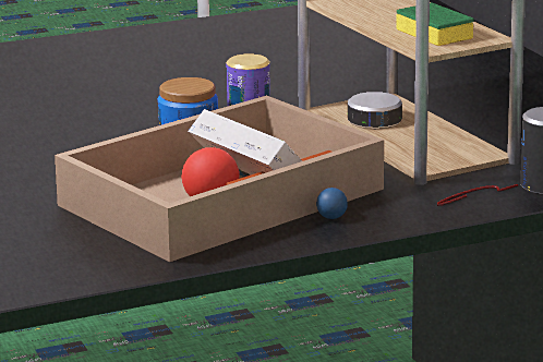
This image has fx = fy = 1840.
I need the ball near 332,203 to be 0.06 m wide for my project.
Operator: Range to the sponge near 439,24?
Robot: 2.63 m.
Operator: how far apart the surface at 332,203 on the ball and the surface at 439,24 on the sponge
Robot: 0.32 m.
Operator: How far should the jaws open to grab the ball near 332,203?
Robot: 0.04 m.
